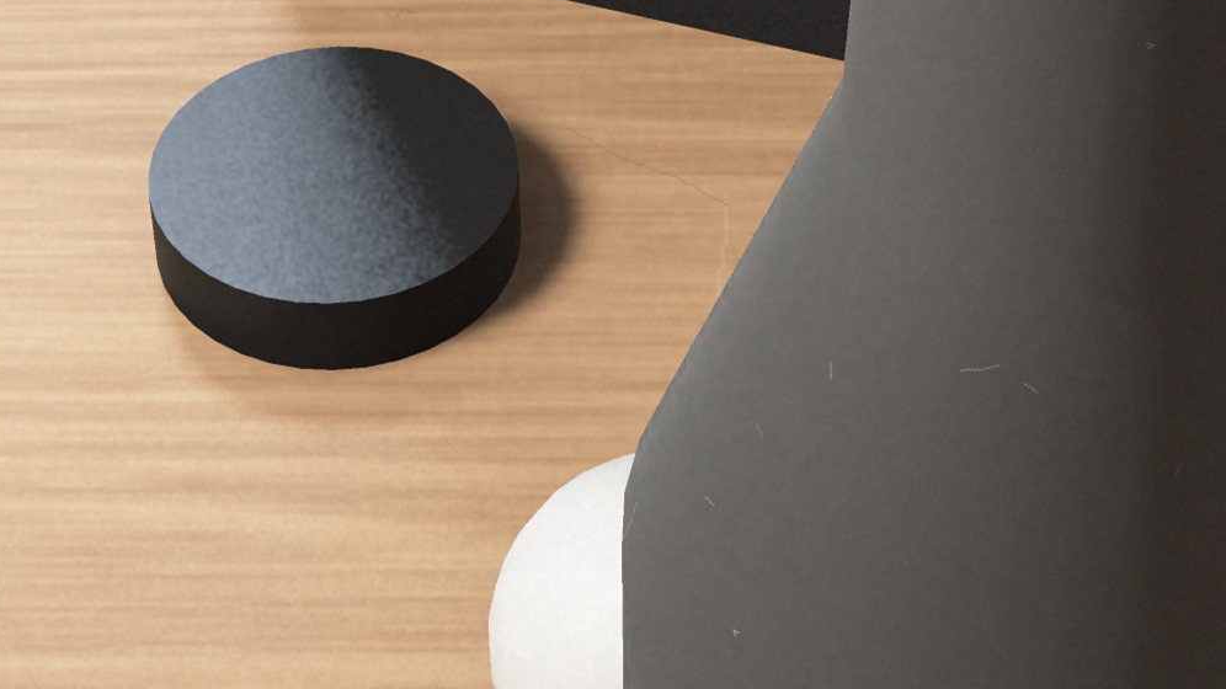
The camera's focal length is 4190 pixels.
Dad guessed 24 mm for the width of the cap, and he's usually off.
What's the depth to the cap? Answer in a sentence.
It's 497 mm away.
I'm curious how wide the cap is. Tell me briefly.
Probably around 44 mm.
